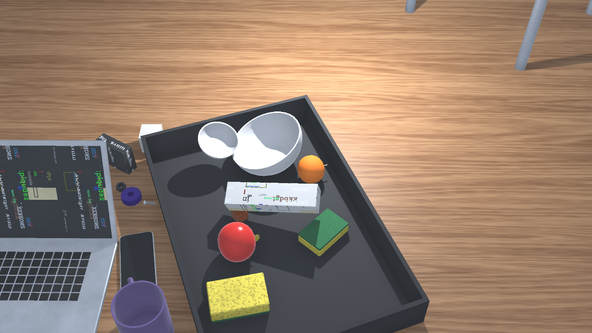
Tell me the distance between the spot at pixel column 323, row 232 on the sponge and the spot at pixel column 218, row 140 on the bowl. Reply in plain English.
It comes to 33 centimeters.
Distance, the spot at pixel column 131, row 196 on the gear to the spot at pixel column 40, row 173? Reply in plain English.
20.1 centimeters
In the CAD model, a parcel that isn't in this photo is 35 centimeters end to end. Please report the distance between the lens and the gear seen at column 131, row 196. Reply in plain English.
It's roughly 135 centimeters from the lens.
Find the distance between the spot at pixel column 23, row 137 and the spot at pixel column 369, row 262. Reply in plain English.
Somewhere around 88.1 centimeters.
